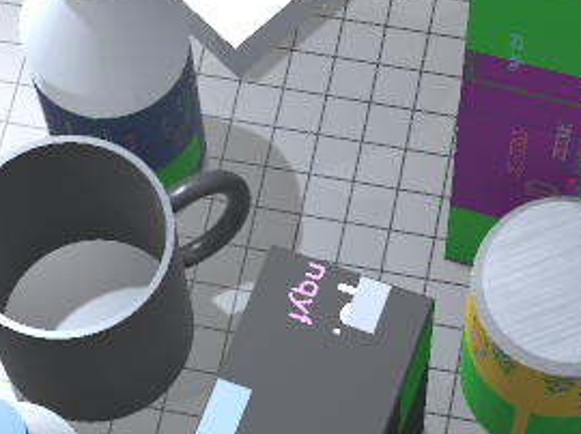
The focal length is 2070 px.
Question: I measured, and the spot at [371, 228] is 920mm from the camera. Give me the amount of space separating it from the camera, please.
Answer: 920mm

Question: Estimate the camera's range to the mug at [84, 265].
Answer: 913mm

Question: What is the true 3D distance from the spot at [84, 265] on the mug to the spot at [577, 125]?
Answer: 254mm

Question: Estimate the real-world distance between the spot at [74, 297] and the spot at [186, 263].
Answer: 57mm

